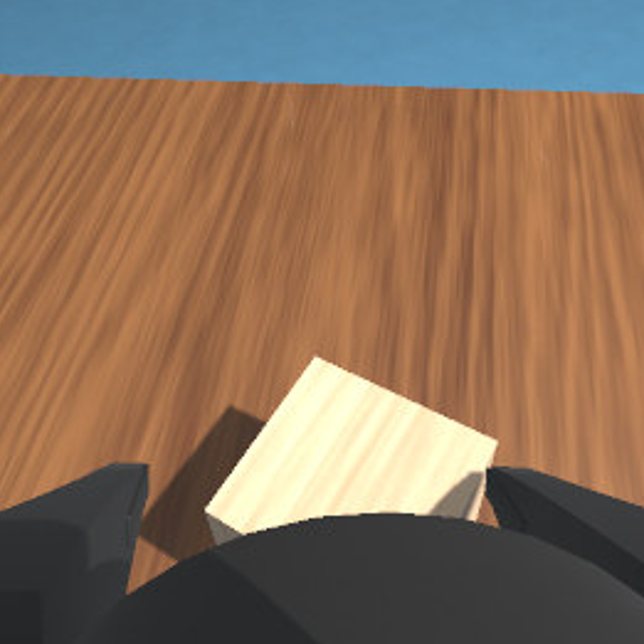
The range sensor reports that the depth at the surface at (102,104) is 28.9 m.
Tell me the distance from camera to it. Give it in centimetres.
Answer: That 28.9 m doesn't fit this picture. I'd estimate 28.9 centimetres.
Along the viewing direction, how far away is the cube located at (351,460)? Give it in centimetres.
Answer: 14.3 centimetres
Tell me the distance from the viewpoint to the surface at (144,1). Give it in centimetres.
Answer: 194.2 centimetres
